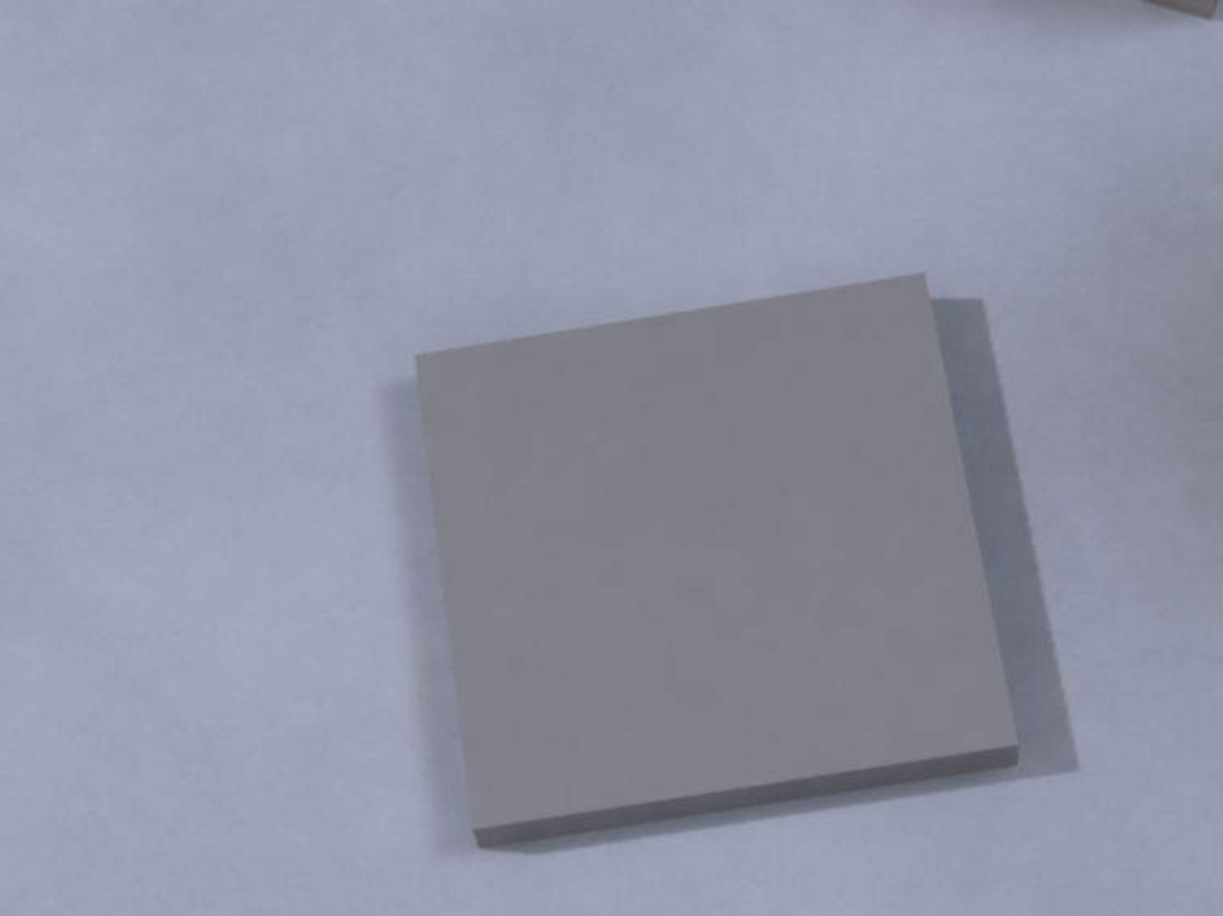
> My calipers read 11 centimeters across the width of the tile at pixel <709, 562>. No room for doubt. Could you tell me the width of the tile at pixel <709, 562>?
Based on your figure, 11 centimeters.
